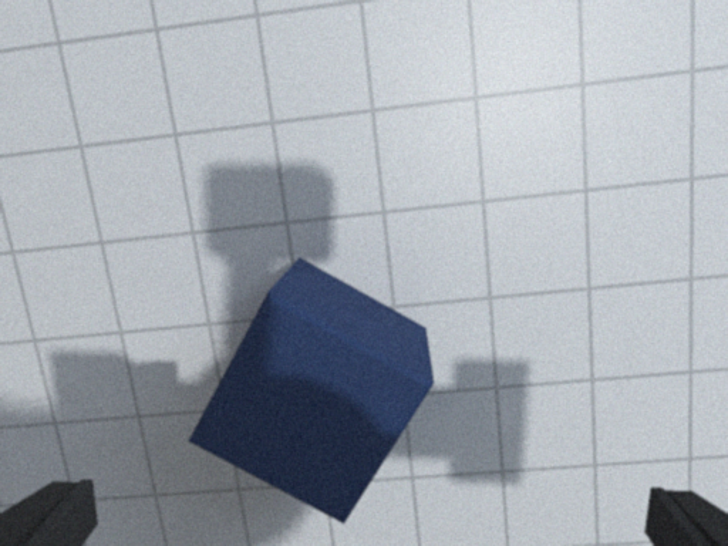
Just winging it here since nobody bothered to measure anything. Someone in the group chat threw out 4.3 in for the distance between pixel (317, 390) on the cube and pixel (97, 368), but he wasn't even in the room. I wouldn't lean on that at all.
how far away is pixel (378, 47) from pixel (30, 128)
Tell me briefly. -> From pixel (30, 128) to pixel (378, 47) it is 4.4 in.
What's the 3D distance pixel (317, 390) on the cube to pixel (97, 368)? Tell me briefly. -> Taking depth into account, pixel (317, 390) on the cube and pixel (97, 368) are 3.8 in apart.
